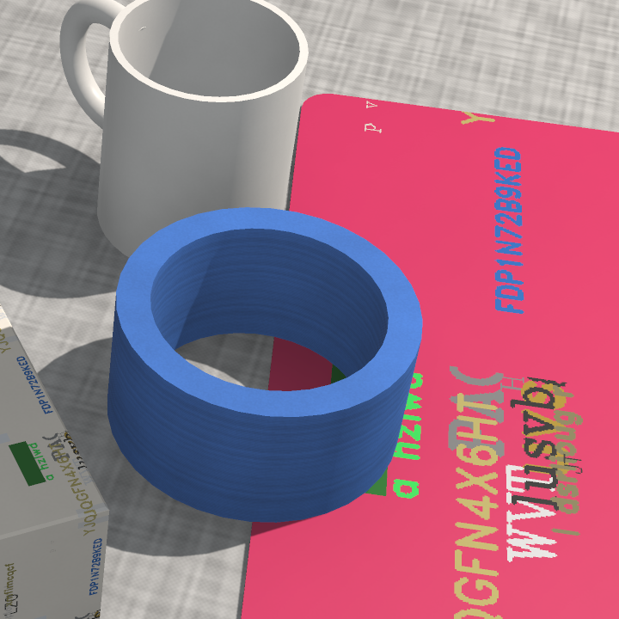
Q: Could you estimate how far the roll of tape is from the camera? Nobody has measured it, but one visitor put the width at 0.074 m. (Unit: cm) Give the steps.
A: True size ≈ 9.4 cm
Endpoints: (112, 341), (410, 388)
Size in the image = √((410 - 112)² + (388 - 341)²) = 302 px
Focal length ≈ 1930 px
Depth = focal length × true size / size in the image = 1930 × 9.4 / 302 = 60.1 cm
